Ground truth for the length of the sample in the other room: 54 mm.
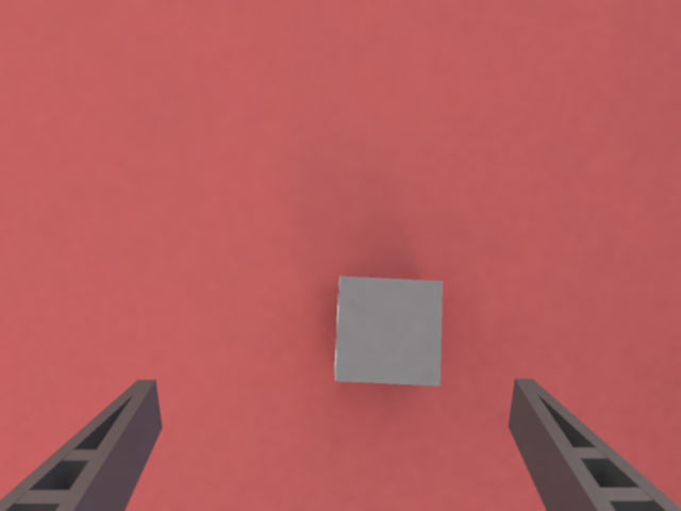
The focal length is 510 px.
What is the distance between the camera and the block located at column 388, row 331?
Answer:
221 mm.
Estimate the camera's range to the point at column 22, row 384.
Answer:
259 mm.
